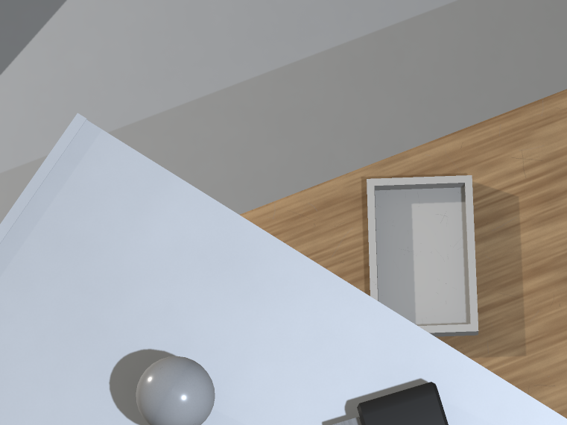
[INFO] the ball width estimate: 3.9 cm.
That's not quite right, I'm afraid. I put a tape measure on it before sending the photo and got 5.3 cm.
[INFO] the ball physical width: 5.3 cm.
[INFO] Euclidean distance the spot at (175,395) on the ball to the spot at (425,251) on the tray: 88.8 cm.
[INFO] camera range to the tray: 216.1 cm.
